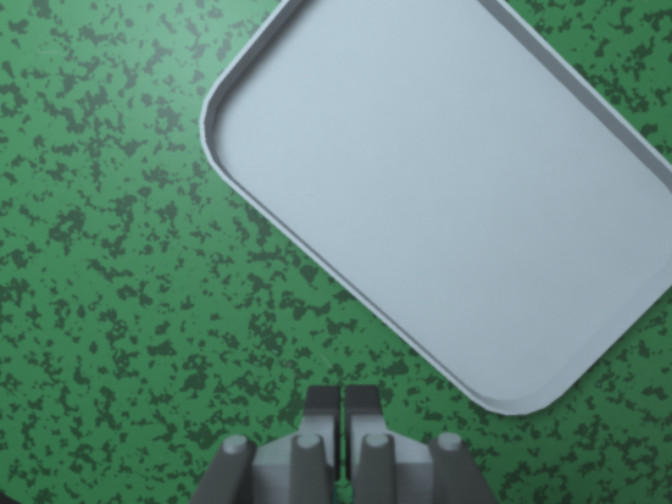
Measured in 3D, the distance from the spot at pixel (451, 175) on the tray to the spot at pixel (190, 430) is 23.1 cm.
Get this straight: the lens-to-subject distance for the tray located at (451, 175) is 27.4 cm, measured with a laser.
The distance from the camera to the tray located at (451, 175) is 27.4 cm.
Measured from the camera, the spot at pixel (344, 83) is 27.1 cm away.
